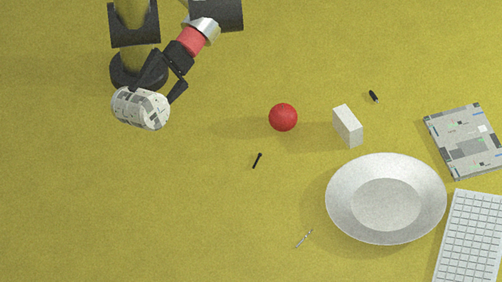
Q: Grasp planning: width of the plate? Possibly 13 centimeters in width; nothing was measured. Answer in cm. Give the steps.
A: Depth ≈ 484.3 cm
Edges: (325, 198), (446, 198)
Apparent span = 446 − 325 = 121 px
Focal length ≈ 2250 px
Real span = depth × apparent span / focal length = 484.3 × 121 / 2250 = 26.0 cm
